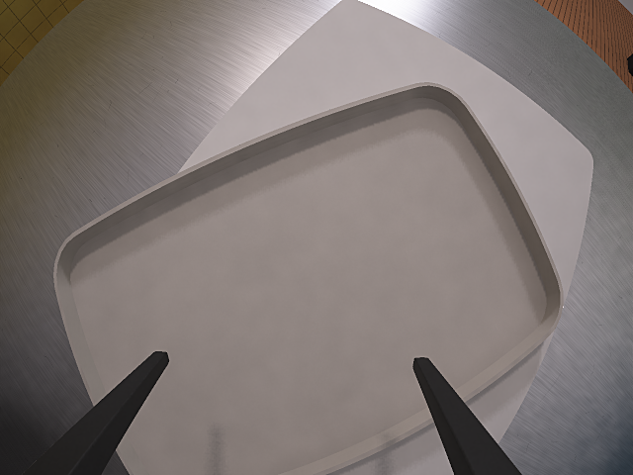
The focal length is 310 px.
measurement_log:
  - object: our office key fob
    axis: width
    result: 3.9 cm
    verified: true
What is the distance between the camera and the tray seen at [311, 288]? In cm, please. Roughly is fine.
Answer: 16
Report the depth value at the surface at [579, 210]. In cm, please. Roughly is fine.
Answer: 18
